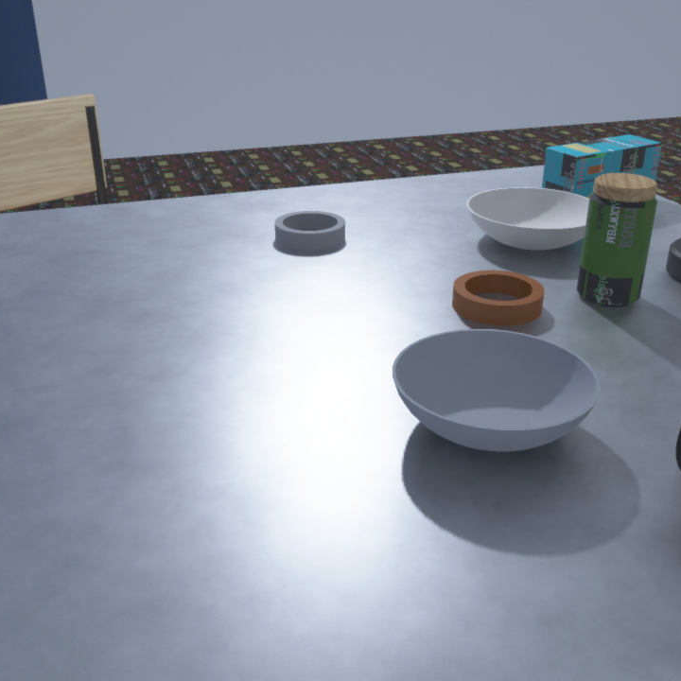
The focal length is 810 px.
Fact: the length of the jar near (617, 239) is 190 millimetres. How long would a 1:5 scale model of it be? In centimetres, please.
That comes to 3.8 cm.

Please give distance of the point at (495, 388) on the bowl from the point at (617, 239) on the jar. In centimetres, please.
It comes to 32.9 cm.

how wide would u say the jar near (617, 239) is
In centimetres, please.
8.7 cm wide.

